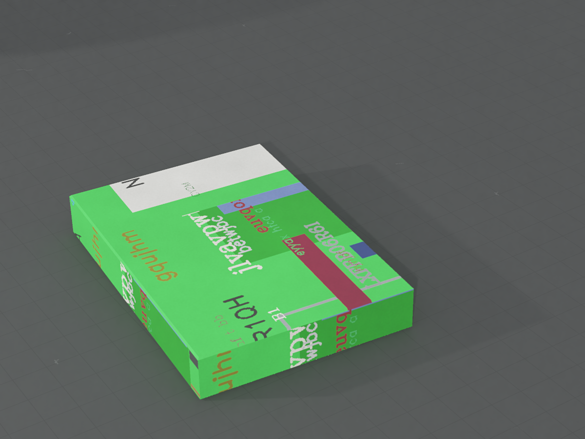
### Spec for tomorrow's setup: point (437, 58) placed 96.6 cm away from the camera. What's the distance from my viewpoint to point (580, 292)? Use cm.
61.9

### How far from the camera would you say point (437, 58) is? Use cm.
81.1

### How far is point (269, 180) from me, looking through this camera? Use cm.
66.1

